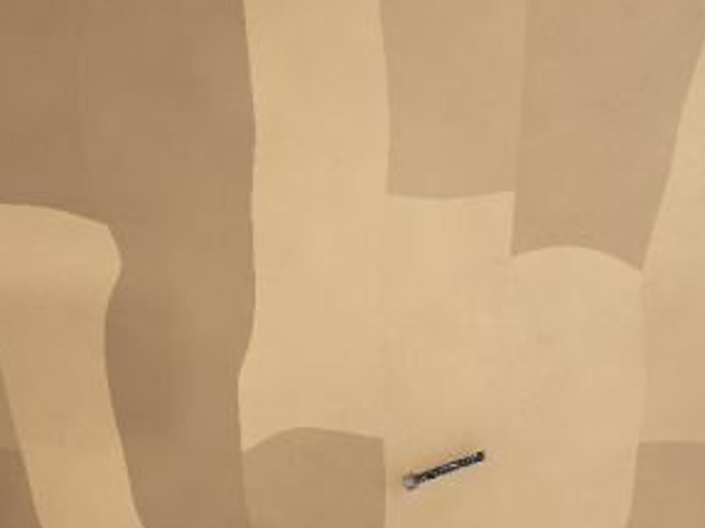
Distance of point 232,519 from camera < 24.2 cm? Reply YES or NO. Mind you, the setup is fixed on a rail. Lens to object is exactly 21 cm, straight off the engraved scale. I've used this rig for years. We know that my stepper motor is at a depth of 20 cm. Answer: YES
